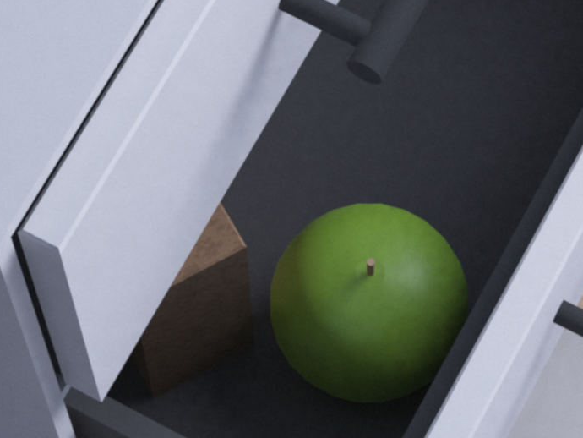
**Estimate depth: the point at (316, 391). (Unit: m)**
It's 0.887 m away.

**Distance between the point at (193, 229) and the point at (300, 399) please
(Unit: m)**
Around 0.15 m, point to point.

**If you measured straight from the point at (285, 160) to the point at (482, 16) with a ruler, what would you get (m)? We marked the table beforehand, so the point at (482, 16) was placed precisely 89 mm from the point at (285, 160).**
Straight line: 0.089 m.

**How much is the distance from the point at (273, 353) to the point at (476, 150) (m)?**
Straight line: 0.102 m.

